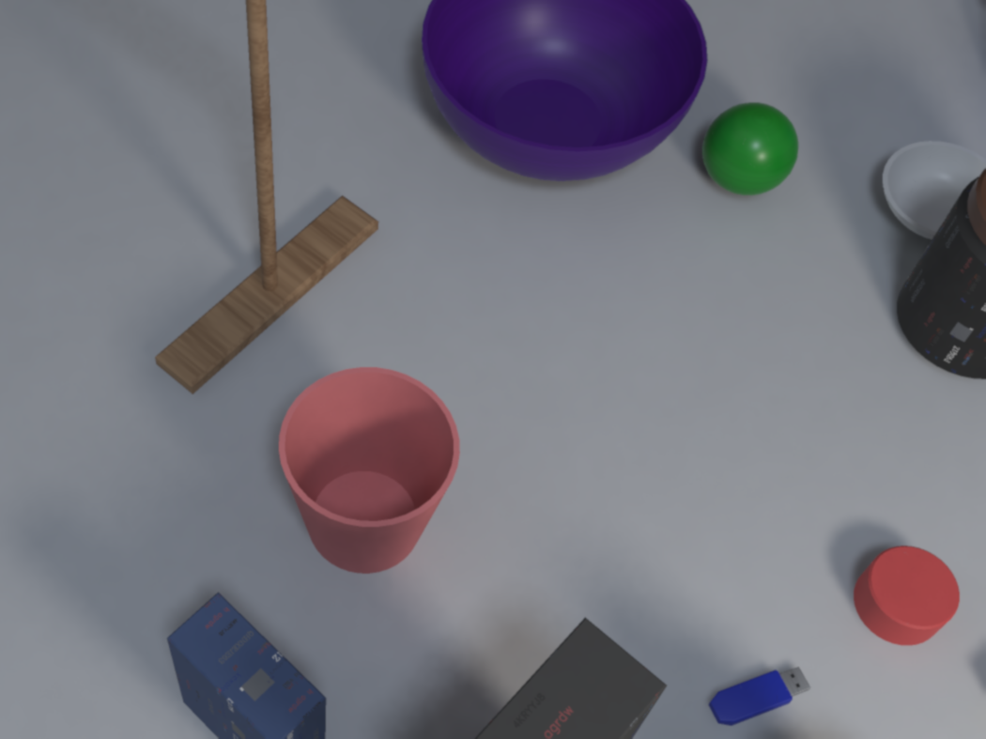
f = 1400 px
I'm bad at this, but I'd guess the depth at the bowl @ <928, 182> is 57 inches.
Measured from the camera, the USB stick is 27.6 inches away.
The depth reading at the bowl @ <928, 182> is 34.5 inches.
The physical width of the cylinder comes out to 2 inches.
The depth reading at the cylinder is 27.9 inches.
